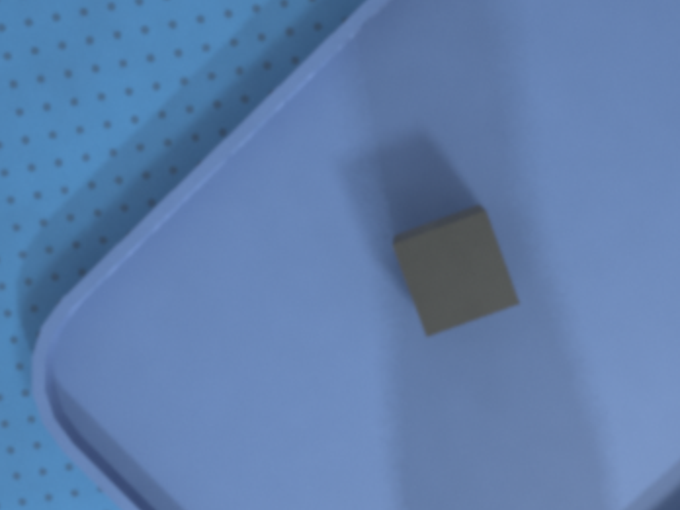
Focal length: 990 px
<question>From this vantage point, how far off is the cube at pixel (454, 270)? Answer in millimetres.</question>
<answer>268 mm.</answer>
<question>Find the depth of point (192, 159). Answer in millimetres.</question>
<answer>301 mm.</answer>
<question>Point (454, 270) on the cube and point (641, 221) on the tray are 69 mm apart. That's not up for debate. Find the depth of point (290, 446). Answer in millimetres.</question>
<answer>332 mm.</answer>
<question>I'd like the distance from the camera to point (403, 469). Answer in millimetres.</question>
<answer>330 mm.</answer>
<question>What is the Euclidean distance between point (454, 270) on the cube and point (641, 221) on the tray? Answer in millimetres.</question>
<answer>69 mm.</answer>
